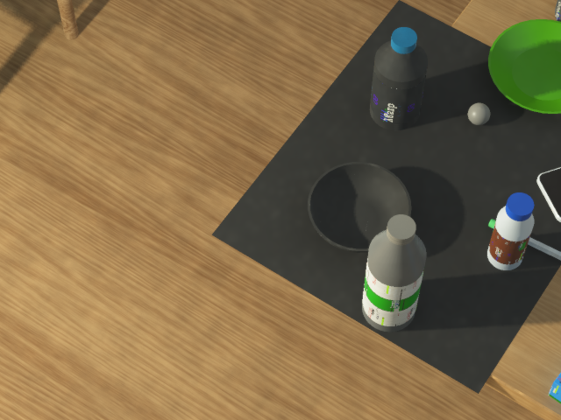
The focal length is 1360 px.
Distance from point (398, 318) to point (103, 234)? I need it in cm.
Around 105 cm, point to point.
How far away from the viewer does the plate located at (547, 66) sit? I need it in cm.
The plate located at (547, 66) sits about 175 cm away.
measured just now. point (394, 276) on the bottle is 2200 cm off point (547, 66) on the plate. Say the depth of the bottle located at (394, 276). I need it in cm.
Its depth is about 145 cm.
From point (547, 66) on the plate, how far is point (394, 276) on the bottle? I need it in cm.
About 46 cm, going by the photo. Is 2200 cm a typo?
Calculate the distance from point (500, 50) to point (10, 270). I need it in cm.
It's about 108 cm.
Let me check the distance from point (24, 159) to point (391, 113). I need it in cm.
Close to 109 cm.
